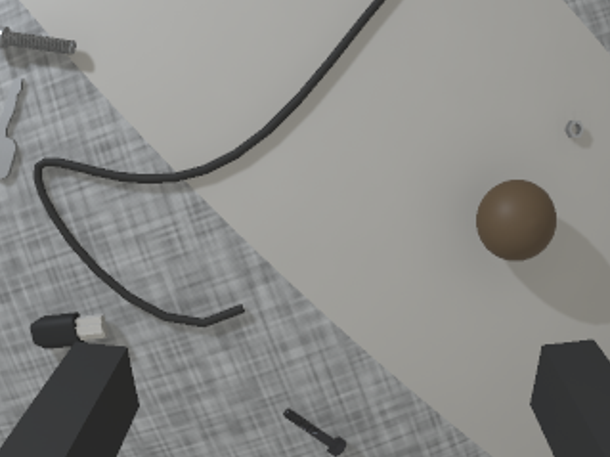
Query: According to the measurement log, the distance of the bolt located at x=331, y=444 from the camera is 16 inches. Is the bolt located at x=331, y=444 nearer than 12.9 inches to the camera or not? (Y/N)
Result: N
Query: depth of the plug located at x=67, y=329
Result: roughly 14.8 inches
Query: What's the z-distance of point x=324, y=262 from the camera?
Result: roughly 15.7 inches
